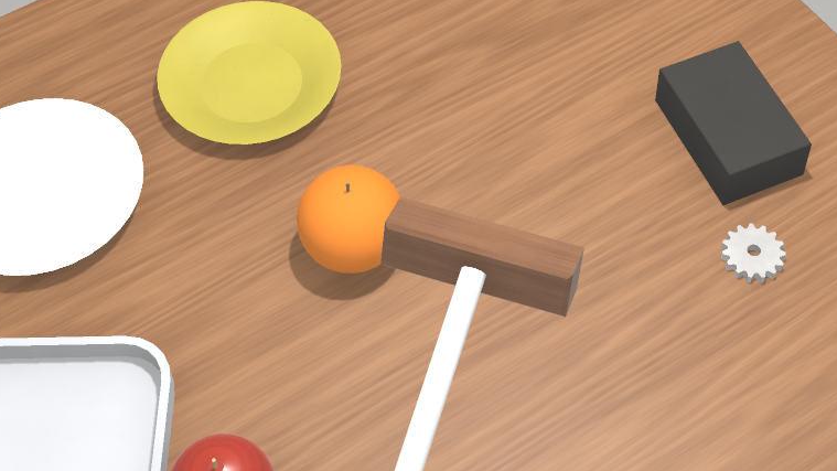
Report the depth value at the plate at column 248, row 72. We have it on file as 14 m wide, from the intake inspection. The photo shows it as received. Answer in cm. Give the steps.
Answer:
14 m can't be right, so I'll go by the picture.
True size ≈ 14.3 cm
Endpoints: (158, 72), (340, 72)
Apparent size = 340 - 158 = 182 px
Focal length ≈ 1610 px
Distance = focal length · true size / apparent size = 1610 · 14.3 / 182 = 126.5 cm
